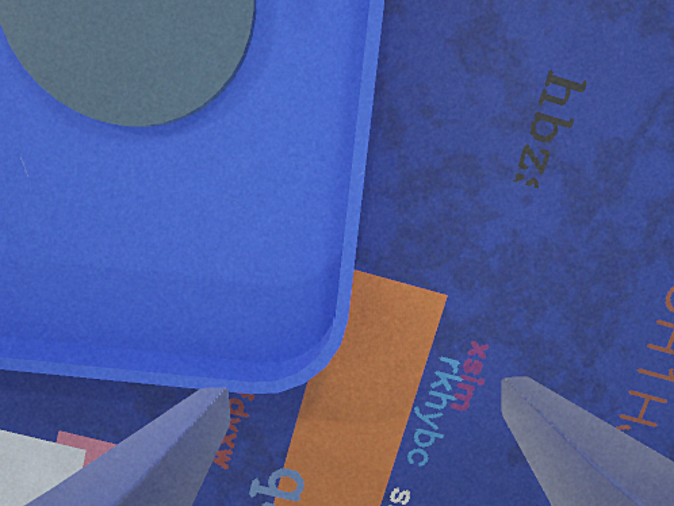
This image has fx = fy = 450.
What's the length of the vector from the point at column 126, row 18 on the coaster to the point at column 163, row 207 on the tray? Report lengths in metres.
Around 0.067 meters
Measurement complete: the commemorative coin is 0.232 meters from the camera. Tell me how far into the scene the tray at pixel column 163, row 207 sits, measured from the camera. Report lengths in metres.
Around 0.178 meters
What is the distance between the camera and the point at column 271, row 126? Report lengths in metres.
Around 0.171 meters
